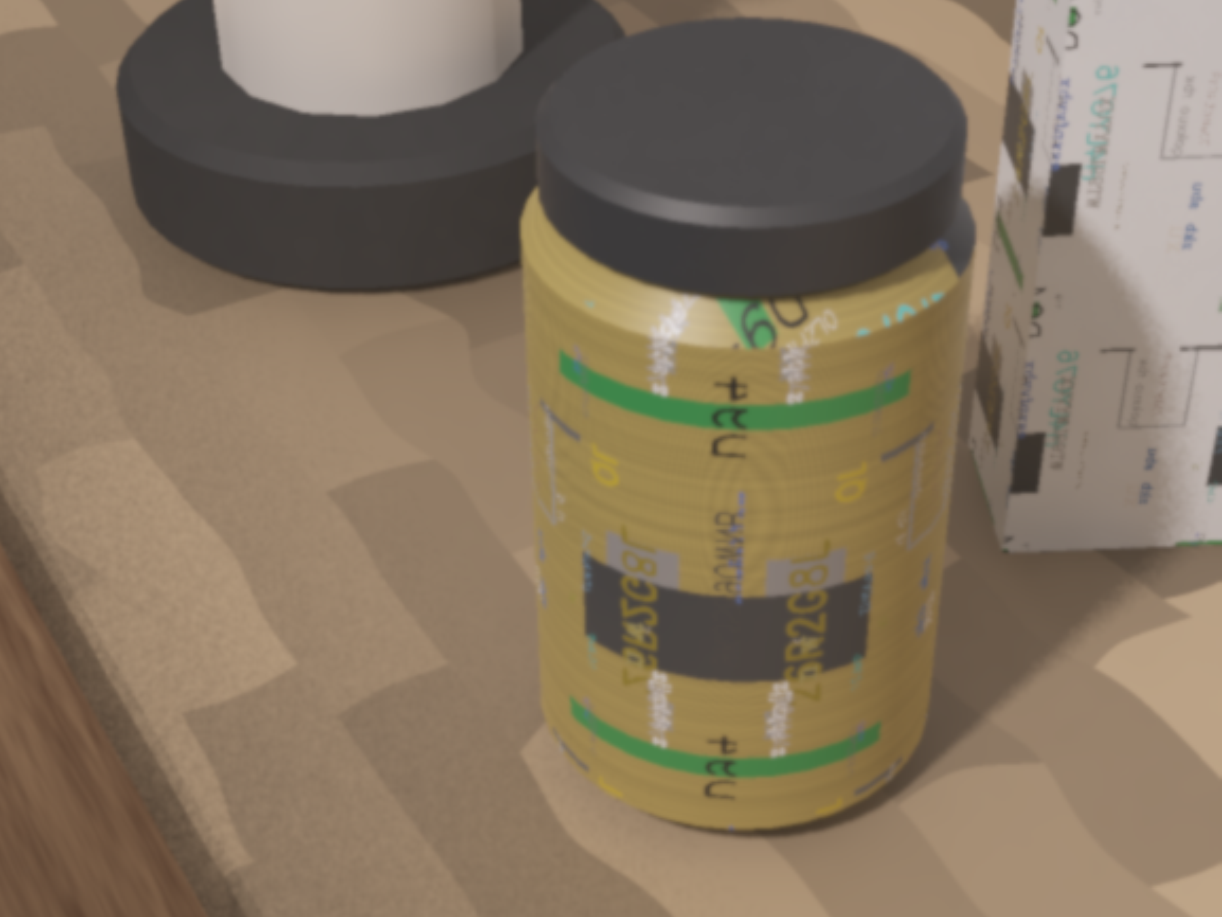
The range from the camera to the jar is 31 cm.
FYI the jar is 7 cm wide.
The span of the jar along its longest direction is 14 cm.
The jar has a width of 7 cm.
